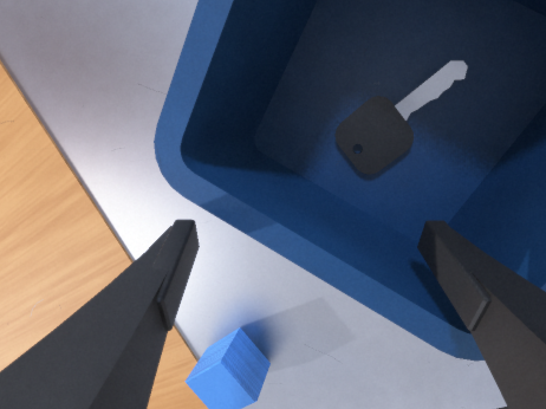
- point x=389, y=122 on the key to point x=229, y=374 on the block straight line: 135 mm
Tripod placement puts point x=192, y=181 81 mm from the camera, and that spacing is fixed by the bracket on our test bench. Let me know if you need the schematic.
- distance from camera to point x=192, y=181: 81 mm
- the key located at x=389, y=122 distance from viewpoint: 118 mm
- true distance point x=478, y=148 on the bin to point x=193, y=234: 109 mm
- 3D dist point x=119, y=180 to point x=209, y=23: 119 mm
